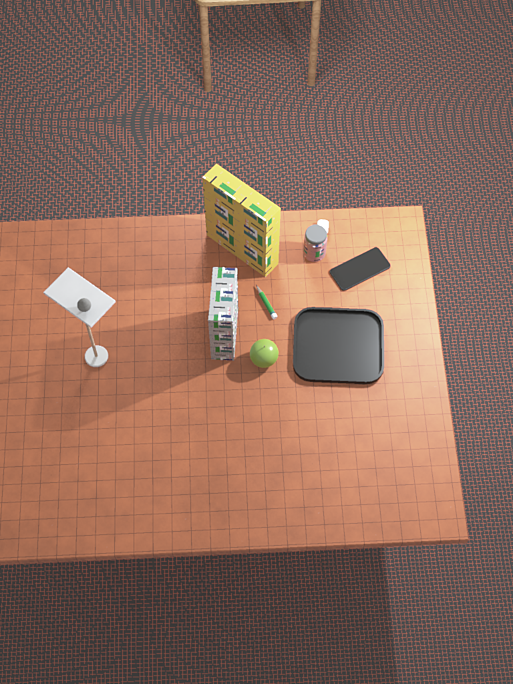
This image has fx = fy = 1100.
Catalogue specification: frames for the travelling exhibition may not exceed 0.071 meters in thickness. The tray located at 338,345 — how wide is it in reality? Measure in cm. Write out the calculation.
Depth ~ 283.6 cm
Edges: (293, 343), (383, 347)
Size in pixels = sqrt((383 - 293)**2 + (347 - 343)**2) = 90 px
Actual size = depth * size in pixels / focal length = 283.6 * 90 / 1100 = 23.2 cm
